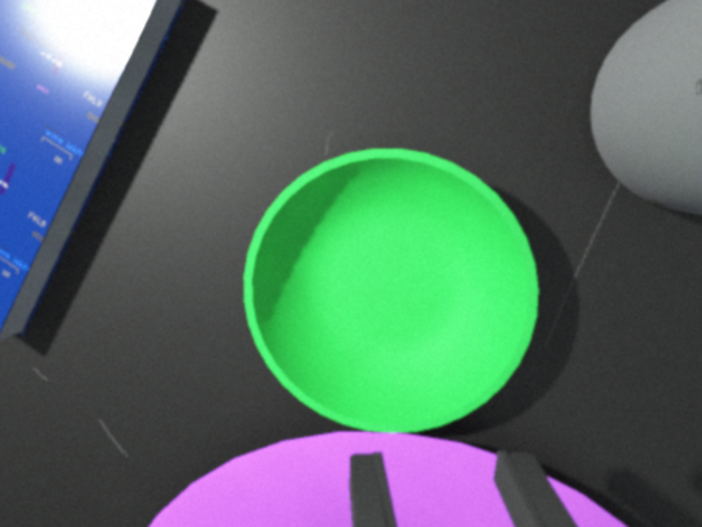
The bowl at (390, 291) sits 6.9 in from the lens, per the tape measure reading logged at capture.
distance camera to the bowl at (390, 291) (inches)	6.9
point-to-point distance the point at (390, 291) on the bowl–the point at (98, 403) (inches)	4.7
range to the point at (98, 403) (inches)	7.8
